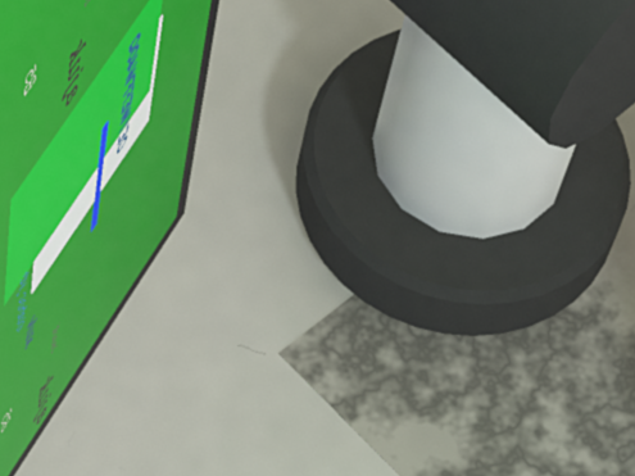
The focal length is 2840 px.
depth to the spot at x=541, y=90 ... 1.013 meters
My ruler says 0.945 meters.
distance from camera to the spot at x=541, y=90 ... 0.945 meters
